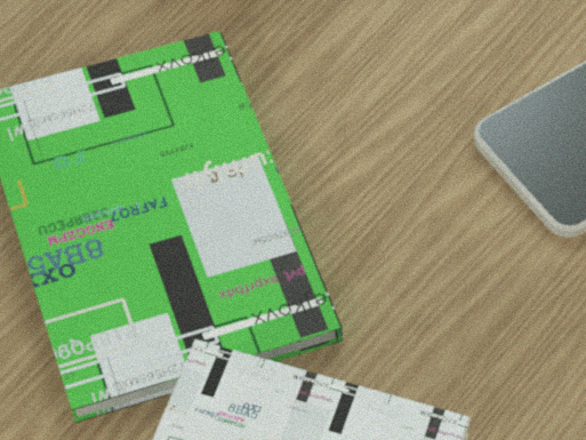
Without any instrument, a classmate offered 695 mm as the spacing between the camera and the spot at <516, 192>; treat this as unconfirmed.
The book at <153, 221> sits 770 mm from the camera.
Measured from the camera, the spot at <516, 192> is 787 mm away.
